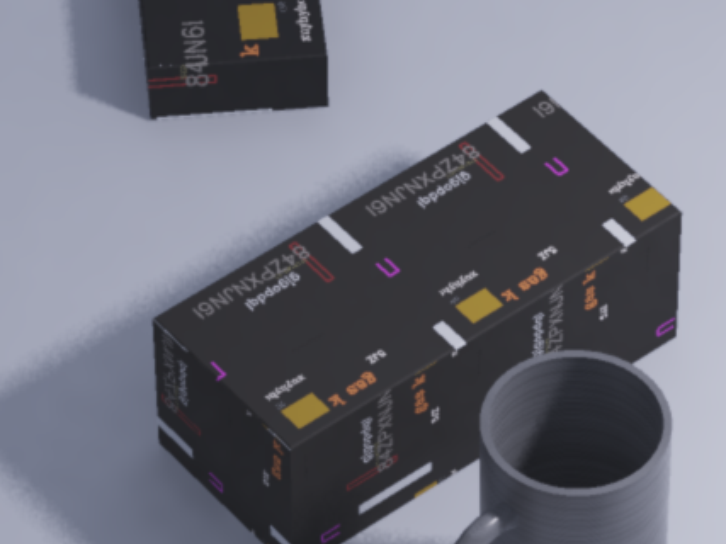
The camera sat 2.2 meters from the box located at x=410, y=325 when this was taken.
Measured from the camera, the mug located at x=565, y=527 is 2.11 meters away.
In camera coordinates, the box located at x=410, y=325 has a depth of 2.2 meters.
